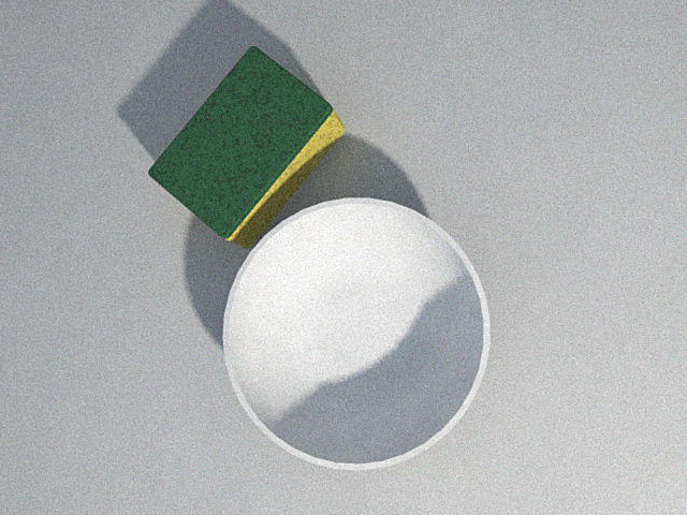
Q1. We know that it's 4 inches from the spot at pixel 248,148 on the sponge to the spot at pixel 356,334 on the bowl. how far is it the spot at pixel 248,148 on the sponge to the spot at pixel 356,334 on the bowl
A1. 4 inches, as you mentioned.

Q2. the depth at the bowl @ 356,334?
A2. It's 14 inches away.

